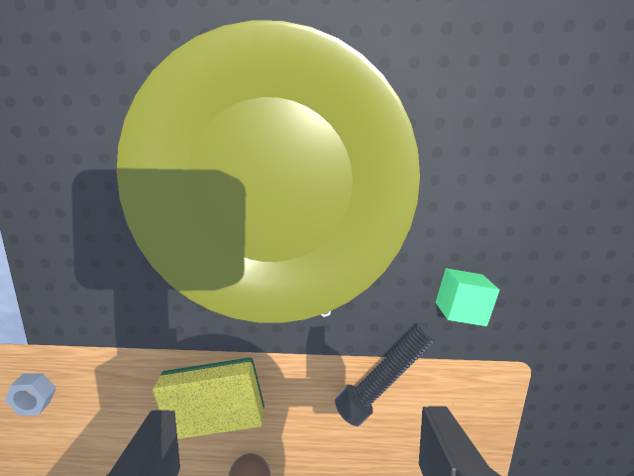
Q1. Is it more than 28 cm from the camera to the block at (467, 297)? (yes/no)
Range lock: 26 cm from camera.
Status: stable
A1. No.

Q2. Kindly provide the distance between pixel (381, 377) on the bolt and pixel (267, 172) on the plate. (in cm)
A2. 16 cm.

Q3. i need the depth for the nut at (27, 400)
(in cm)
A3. 29 cm.

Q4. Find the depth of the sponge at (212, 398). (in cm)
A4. 28 cm.

